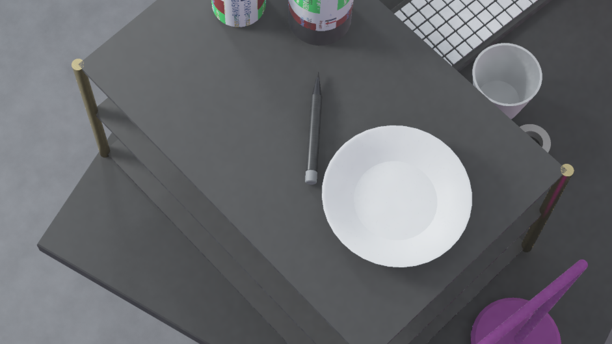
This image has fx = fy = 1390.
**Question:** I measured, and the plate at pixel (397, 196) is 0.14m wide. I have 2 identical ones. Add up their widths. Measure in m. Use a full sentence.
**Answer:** That would be 0.28 meters.

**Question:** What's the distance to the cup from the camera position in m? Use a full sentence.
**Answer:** The cup is at a depth of 1.63 meters.

